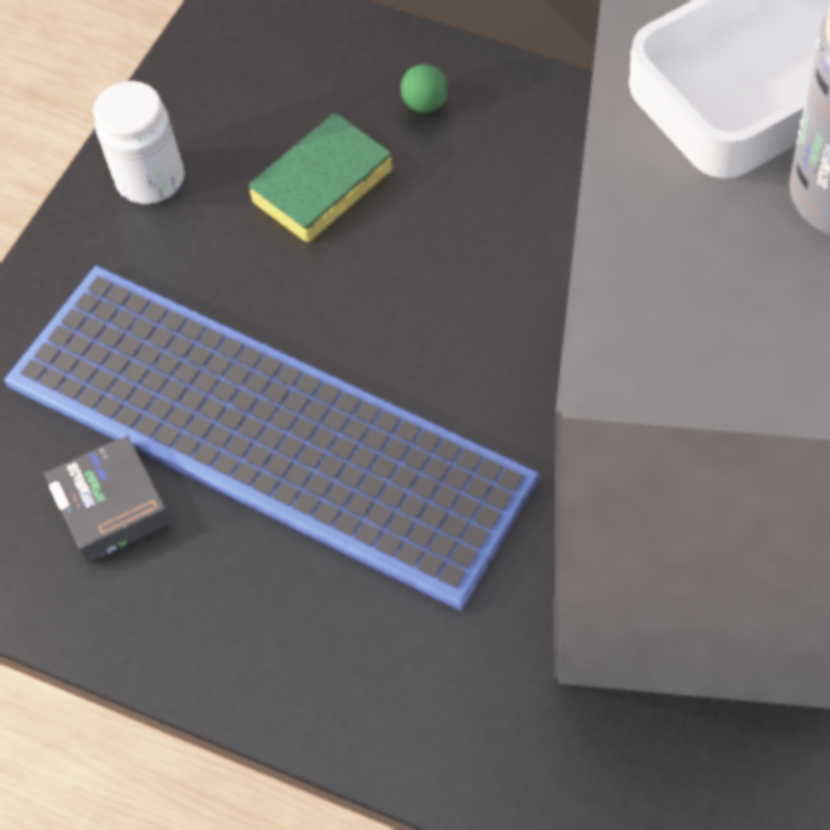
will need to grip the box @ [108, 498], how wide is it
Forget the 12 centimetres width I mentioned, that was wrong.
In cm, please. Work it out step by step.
Distance: about 135.1 cm
Opposite edges: (66, 517), (149, 478)
Apparent size = sqrt((149 - 66)^2 + (517 - 478)^2) = 92 px
Focal length: about 1710 px
Real size = distance * apparent size / focal length = 135.1 * 92 / 1710 = 7.3 cm
